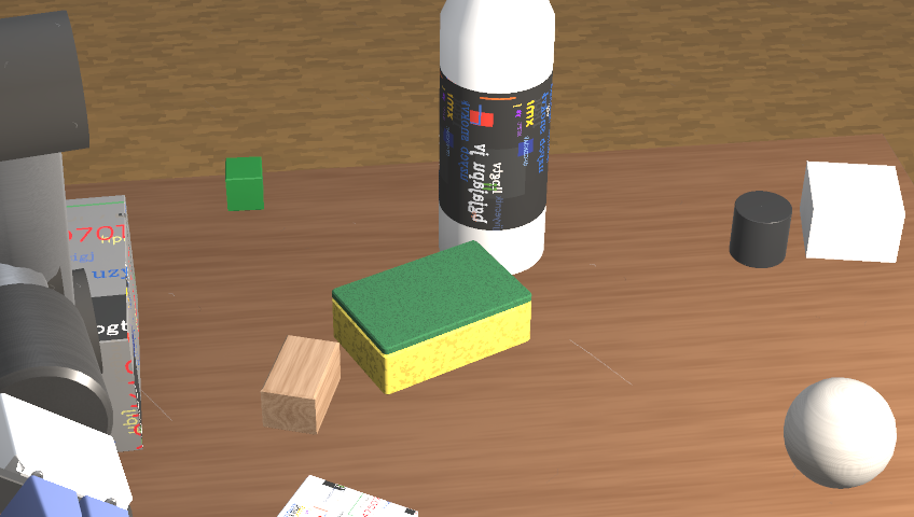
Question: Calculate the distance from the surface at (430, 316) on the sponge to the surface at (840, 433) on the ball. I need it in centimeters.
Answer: 27.2 cm

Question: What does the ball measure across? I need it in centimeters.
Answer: 6.5 cm

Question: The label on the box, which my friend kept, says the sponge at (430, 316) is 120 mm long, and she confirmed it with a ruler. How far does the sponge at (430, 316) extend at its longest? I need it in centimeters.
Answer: 12 cm

